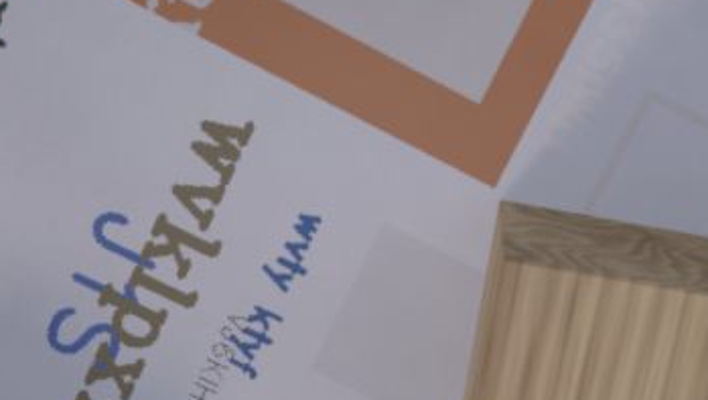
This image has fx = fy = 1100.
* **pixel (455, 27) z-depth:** 17cm
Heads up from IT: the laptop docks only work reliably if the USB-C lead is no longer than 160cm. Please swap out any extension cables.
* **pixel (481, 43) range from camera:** 17cm
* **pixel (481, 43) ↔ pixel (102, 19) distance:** 6cm
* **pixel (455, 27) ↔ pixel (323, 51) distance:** 2cm
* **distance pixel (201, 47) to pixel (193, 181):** 2cm
